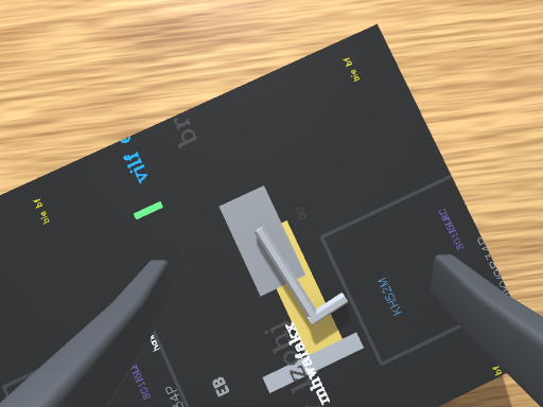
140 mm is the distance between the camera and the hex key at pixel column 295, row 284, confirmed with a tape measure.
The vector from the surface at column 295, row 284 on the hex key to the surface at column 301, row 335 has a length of 23 mm.
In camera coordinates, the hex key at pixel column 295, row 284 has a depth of 140 mm.
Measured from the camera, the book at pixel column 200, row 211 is 145 mm away.
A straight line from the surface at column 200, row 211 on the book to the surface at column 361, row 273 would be 75 mm long.
